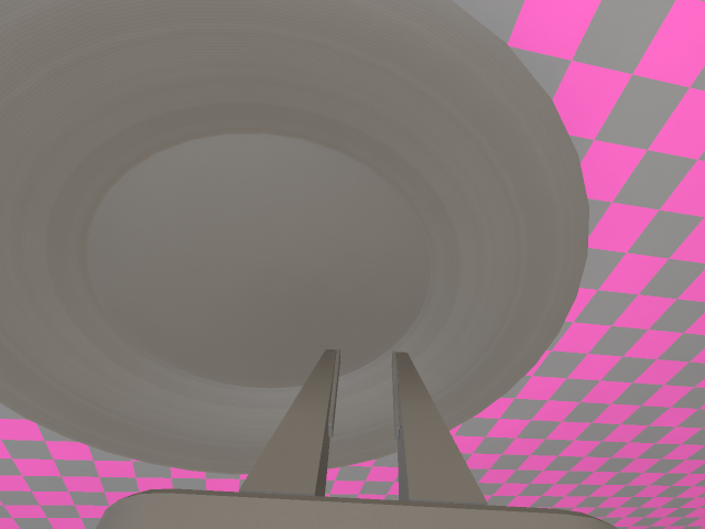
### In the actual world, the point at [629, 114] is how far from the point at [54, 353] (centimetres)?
about 17.8 cm

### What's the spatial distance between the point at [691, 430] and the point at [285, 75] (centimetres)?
about 26.7 cm

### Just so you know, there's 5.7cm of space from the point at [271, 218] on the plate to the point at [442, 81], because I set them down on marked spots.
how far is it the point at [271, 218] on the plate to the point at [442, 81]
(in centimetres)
5.7 cm

